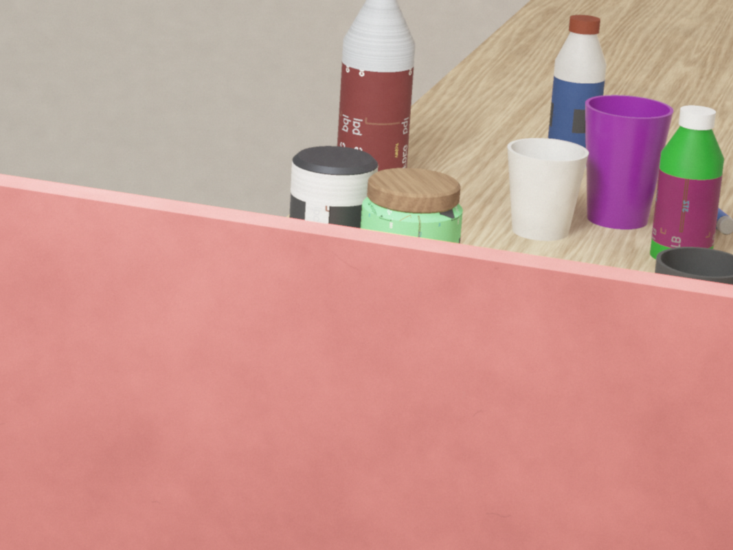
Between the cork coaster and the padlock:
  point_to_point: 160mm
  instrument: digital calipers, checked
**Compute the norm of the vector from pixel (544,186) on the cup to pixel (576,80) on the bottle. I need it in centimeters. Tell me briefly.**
24.5 centimetres

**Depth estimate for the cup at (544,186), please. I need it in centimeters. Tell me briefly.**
Approximately 176.1 centimetres.

